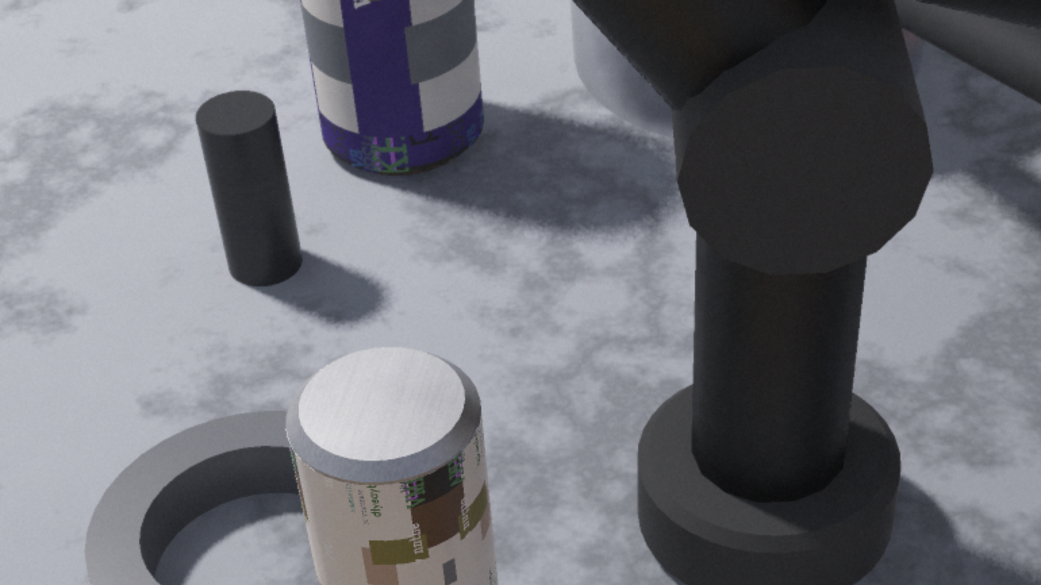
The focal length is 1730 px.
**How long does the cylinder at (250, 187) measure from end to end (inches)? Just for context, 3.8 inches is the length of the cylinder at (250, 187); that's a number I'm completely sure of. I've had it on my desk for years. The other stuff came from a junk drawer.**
3.8

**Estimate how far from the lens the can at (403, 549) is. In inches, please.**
22.3

